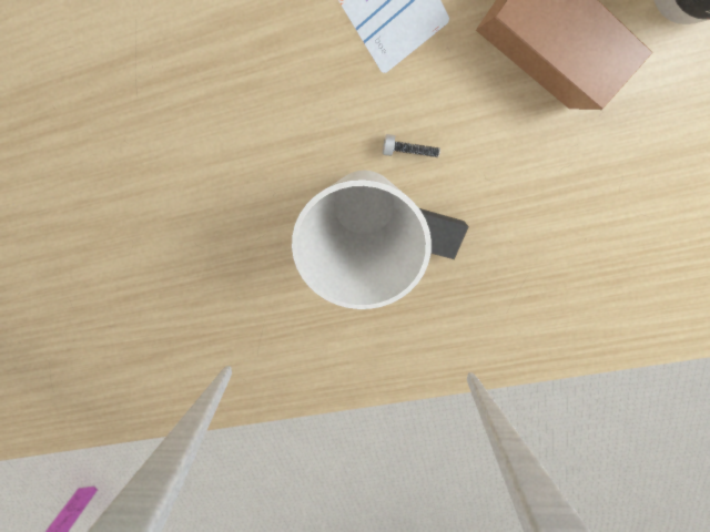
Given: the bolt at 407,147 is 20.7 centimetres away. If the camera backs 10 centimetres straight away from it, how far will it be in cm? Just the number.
30.7
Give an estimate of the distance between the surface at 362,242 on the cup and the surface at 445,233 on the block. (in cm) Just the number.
5.5
